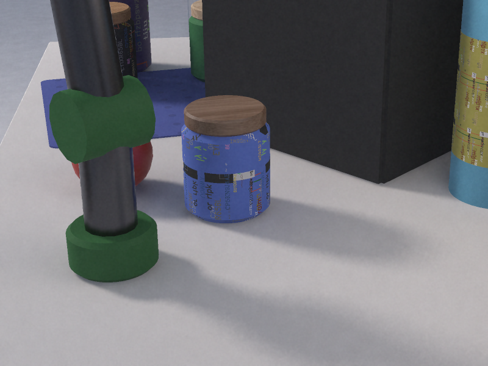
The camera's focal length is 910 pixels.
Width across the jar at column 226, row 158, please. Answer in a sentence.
Measured across, the jar at column 226, row 158 comes to 0.078 m.
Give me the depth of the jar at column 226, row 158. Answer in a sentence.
Seen from the camera, the jar at column 226, row 158 lies at a depth of 0.787 m.
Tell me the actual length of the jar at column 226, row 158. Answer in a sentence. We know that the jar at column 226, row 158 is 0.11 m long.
The longest visible dimension of the jar at column 226, row 158 is 0.11 m.
